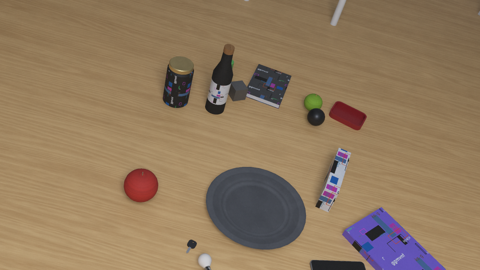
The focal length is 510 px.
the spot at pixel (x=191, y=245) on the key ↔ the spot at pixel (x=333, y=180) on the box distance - 0.42 m
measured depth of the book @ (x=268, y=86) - 1.7 m
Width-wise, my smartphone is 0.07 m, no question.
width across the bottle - 0.06 m
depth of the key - 1.21 m
